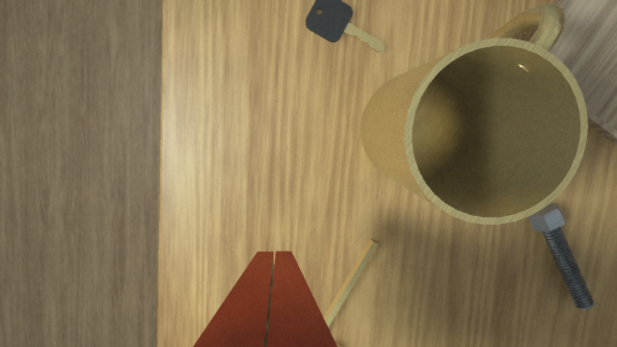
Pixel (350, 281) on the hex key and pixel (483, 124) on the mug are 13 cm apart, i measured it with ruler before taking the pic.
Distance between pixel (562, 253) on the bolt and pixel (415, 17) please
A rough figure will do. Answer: 18 cm
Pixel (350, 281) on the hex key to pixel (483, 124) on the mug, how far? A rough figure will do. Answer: 13 cm
